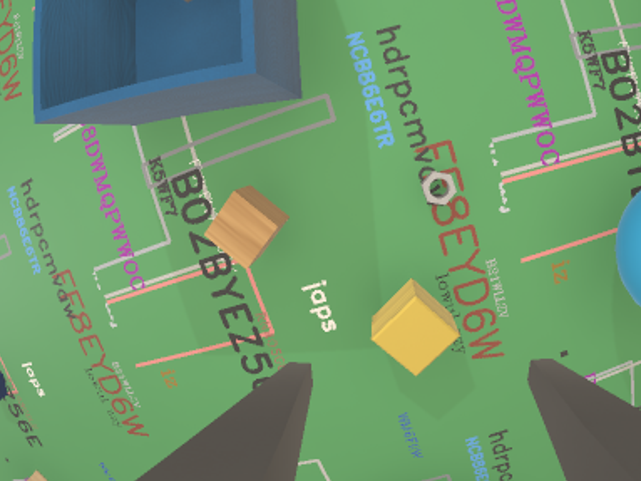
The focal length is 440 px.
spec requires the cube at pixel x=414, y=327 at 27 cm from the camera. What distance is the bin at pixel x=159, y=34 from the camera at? 18 cm
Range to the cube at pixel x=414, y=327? 16.9 cm
